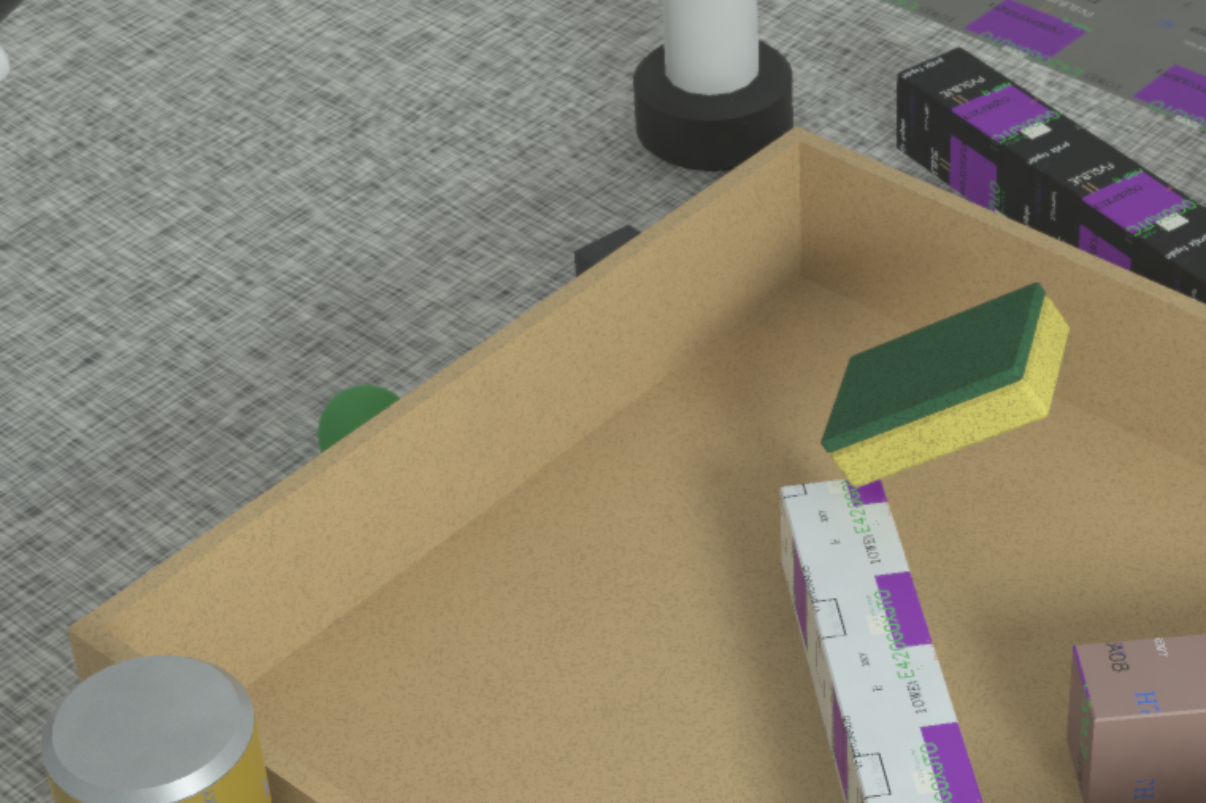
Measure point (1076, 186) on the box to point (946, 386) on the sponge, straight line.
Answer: 0.217m.
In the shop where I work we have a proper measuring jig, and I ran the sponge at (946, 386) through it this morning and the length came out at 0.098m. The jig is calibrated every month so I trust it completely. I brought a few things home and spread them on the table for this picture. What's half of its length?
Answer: 0.049m.
